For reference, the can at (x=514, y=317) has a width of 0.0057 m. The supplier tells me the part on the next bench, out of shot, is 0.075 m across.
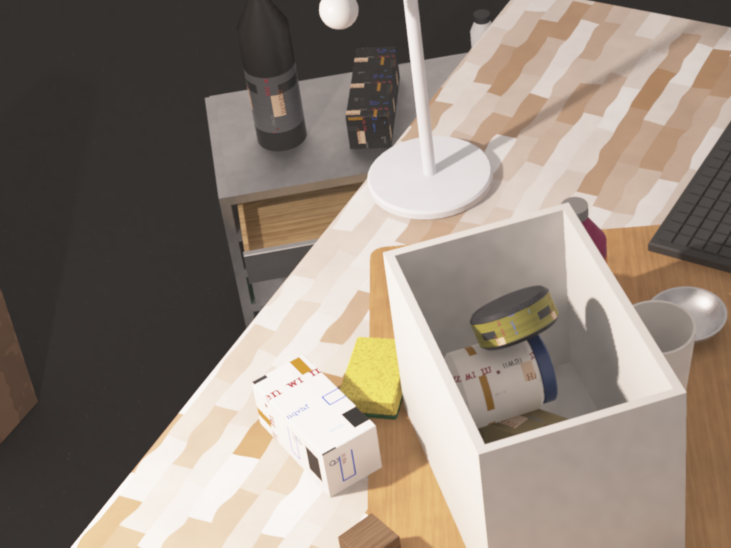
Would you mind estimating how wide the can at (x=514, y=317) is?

It looks closer to 0.08 m, so I'd double-check that 0.0057 m.

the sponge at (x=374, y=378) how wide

0.06 m

